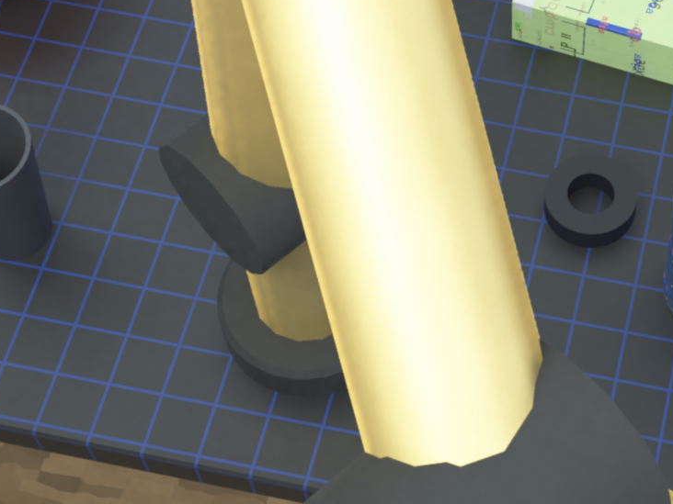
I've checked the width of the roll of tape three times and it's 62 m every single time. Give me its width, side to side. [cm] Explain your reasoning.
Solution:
62 m can't be right, so I'll go by the picture.
Distance from the camera ≈ 115.8 cm
Opposite edges: (544, 201), (636, 201)
Size in the image = 636 - 544 = 92 px
Focal length ≈ 1730 px
Real size = distance from the camera × size in the image / focal length = 115.8 × 92 / 1730 = 6.2 cm
